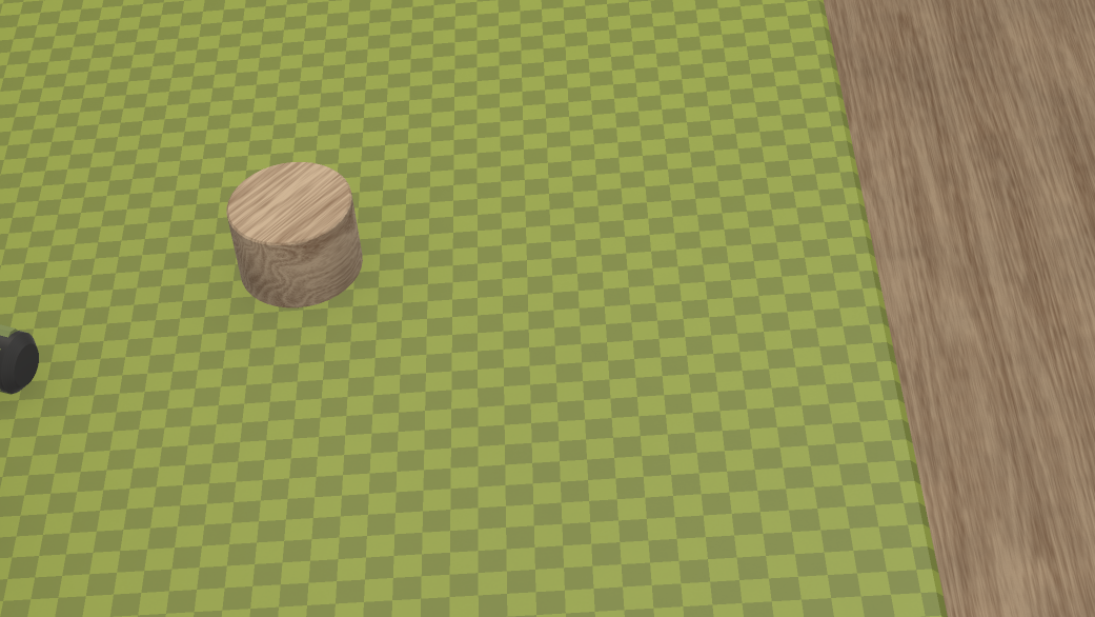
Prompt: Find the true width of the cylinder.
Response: Width-wise, the cylinder comes in at 4 cm.

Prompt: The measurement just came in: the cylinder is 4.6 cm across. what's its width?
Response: Width-wise, the cylinder comes in at 4.6 cm.

